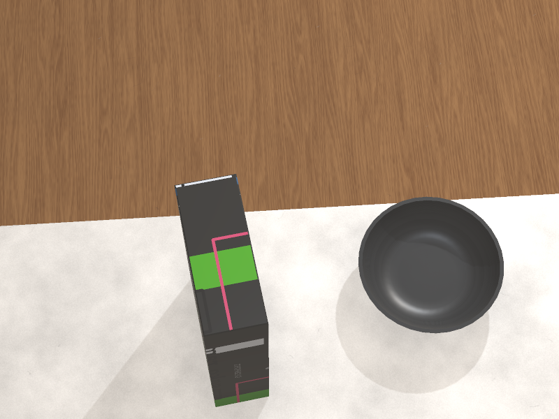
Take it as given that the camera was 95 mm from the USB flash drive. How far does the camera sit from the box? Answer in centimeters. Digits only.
76.3
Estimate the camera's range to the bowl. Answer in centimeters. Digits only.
95.5
